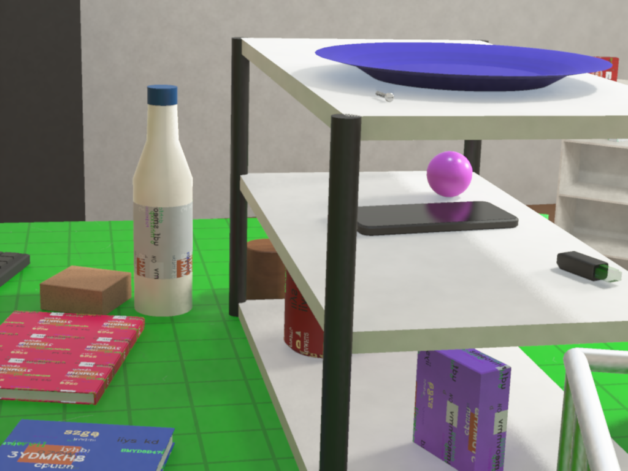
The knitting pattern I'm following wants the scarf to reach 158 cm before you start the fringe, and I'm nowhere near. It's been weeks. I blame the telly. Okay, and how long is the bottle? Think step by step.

Depth: about 113.8 cm
Endpoints: (162, 84), (162, 316)
Size in pixels = 316 - 84 = 232 px
Focal length: about 1140 px
Real size = depth * size in pixels / focal length = 113.8 * 232 / 1140 = 23.2 cm
